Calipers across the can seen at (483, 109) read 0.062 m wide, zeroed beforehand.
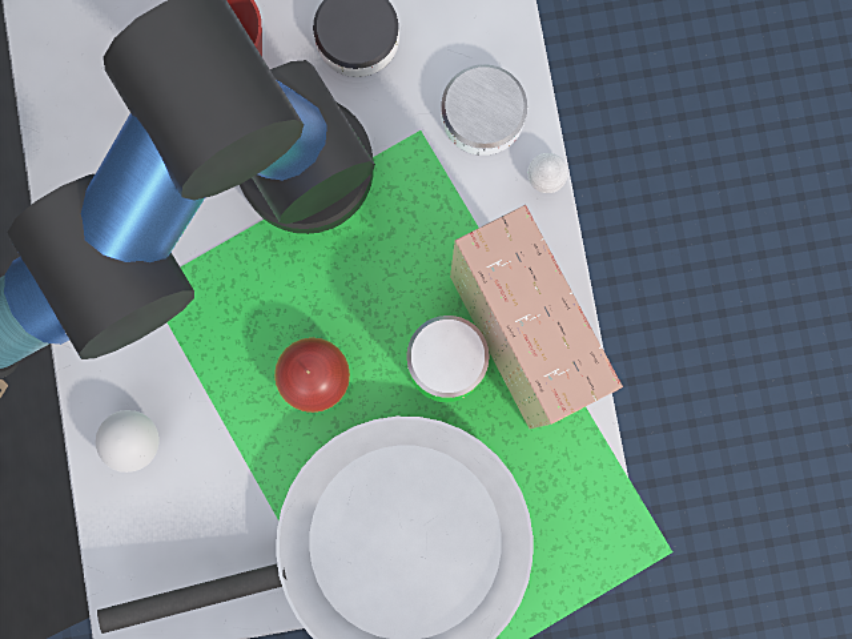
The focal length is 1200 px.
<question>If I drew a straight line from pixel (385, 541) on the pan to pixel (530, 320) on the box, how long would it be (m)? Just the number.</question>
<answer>0.229</answer>
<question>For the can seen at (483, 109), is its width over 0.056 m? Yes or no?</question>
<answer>yes</answer>
